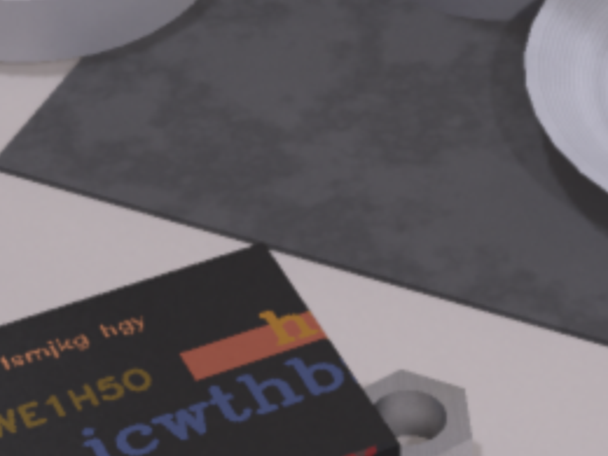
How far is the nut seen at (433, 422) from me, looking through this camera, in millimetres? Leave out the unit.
769

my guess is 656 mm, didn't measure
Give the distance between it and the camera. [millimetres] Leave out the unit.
769

